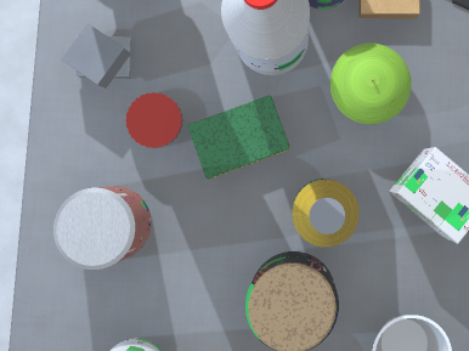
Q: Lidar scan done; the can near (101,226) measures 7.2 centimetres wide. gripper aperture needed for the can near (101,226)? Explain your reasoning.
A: Actual size = 7.2 cm, as given
There's nothing to calculate: the width is 7.2 cm.
